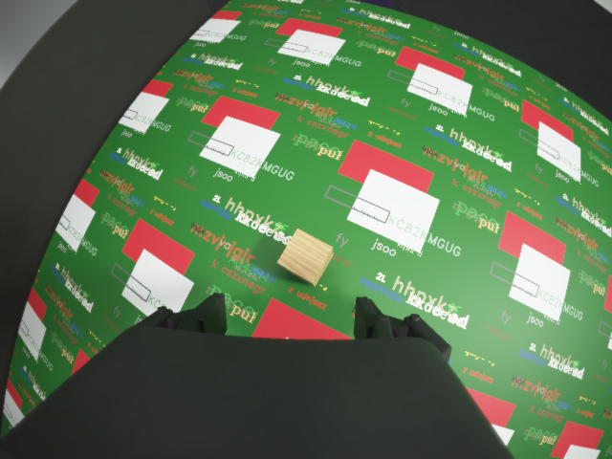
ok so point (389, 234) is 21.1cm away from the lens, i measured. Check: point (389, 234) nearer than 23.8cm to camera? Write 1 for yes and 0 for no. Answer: 1
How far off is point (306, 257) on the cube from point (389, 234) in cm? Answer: 6.7
